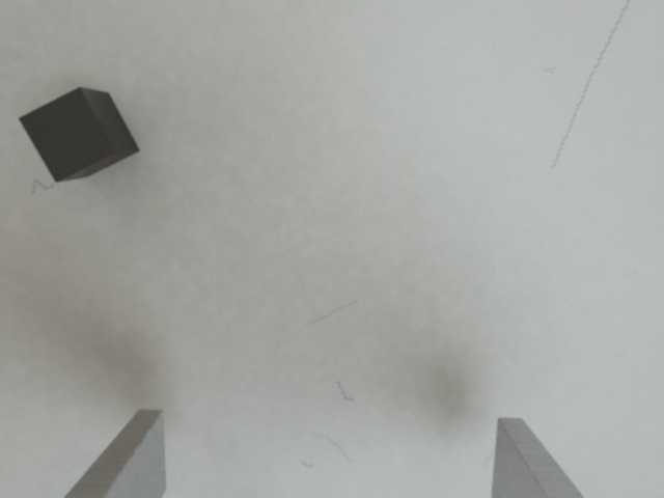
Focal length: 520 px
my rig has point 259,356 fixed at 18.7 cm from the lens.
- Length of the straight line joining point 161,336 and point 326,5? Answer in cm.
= 12.5
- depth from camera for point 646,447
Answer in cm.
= 19.7
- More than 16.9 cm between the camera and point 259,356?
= yep
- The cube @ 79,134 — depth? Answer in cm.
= 15
